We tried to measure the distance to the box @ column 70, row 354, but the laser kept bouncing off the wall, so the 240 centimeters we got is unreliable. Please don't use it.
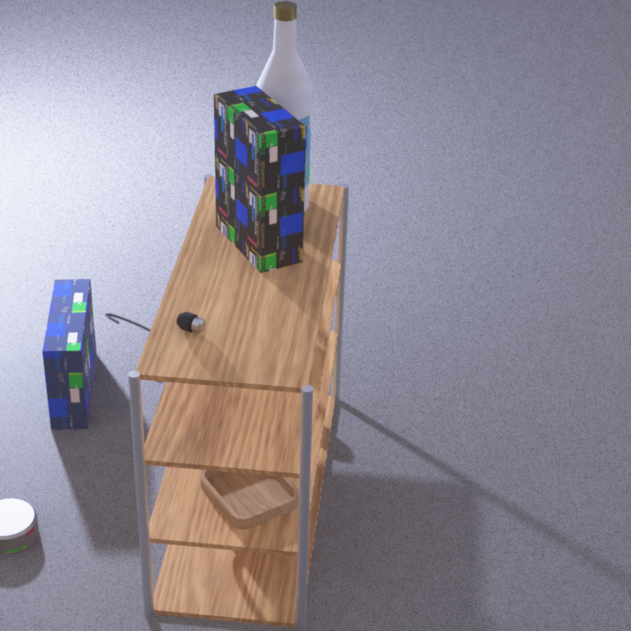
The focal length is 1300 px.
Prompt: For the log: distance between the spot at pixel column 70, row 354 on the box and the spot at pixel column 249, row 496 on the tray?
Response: 43 centimeters

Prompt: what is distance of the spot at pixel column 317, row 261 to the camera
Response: 177 centimeters

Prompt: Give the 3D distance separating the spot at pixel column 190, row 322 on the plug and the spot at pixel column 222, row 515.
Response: 29 centimeters

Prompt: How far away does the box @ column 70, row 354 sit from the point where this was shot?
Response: 201 centimeters

